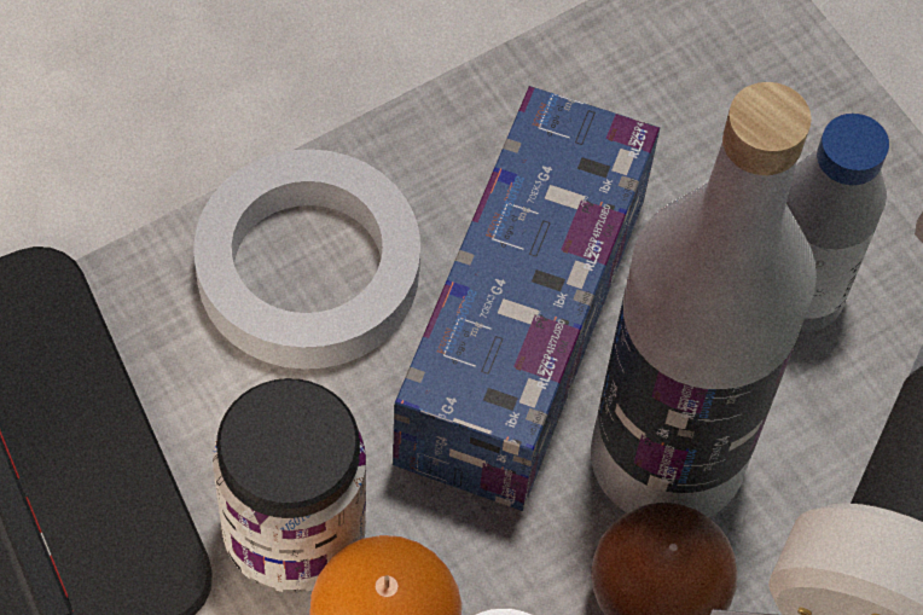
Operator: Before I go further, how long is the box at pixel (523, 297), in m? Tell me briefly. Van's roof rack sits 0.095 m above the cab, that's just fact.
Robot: About 0.199 m.
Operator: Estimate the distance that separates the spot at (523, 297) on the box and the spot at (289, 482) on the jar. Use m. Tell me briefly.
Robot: About 0.157 m.
